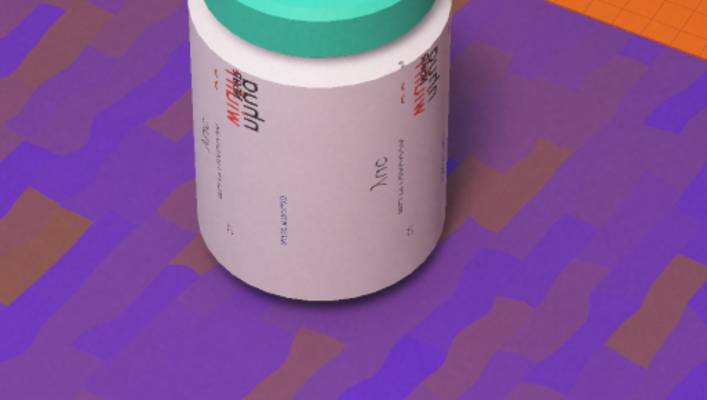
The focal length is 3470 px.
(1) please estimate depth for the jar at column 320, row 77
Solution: around 77.9 centimeters
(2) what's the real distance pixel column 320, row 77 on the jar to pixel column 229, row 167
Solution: around 4.2 centimeters
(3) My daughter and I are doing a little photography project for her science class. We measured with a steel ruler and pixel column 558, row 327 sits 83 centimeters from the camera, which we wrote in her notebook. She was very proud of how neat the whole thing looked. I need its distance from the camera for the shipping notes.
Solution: 83 centimeters
